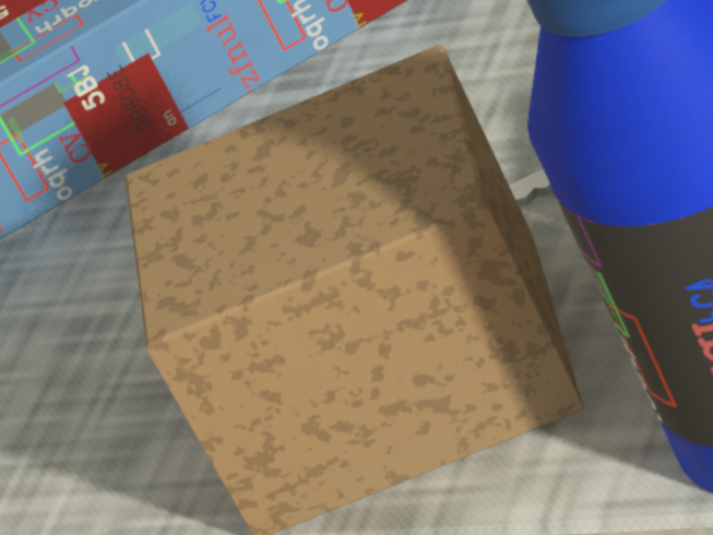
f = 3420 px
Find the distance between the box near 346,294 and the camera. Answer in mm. 684
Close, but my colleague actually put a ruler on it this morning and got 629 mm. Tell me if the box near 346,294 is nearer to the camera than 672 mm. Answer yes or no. Yes
